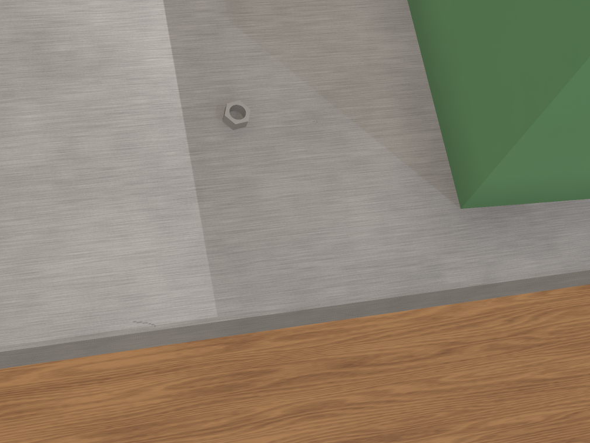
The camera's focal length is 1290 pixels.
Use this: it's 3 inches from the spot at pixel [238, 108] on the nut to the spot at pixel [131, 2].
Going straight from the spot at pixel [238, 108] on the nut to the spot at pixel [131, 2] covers 3 inches.
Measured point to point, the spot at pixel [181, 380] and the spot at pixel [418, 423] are 9 inches apart.
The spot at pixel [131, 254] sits 23 inches from the camera.
